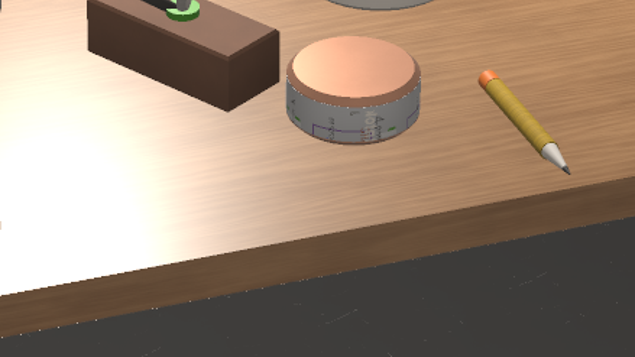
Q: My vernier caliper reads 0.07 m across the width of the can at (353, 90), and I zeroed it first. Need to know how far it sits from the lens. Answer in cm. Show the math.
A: Real span = 7.0 cm (your figure)
Edges: (287, 91), (420, 91)
Span in pixels = 420 - 287 = 133 px
Focal length: about 3820 px
Depth = focal length * real span / span in pixels = 3820 * 7.0 / 133 = 201.1 cm
